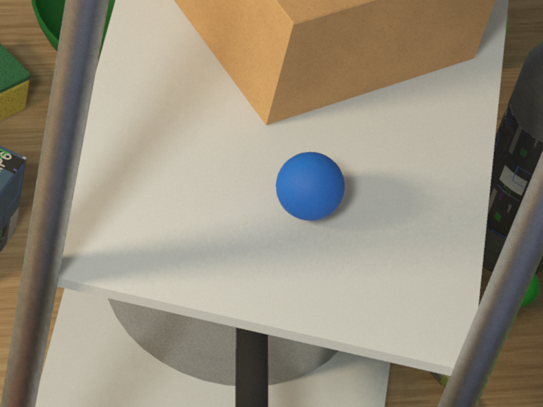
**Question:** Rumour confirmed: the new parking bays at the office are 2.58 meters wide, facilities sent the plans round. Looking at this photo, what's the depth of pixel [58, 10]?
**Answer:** Approximately 1.81 meters.

